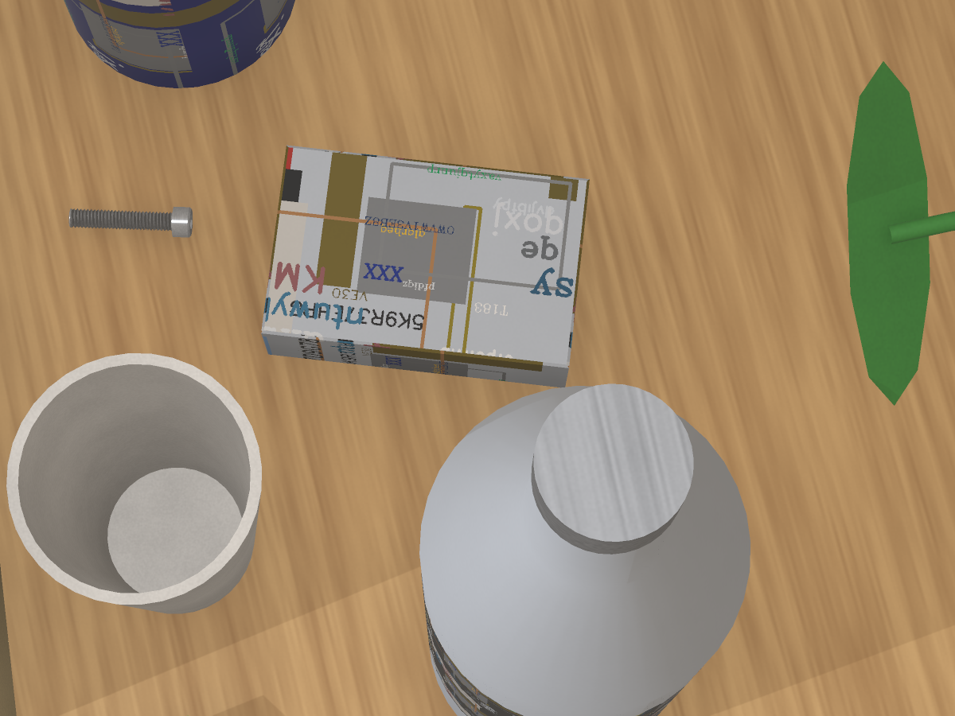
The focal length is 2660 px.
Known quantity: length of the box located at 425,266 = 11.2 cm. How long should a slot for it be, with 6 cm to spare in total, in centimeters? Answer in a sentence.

It works out to 17.2 cm.

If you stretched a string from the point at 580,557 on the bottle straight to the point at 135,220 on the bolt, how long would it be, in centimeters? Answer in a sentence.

I get 40 cm.

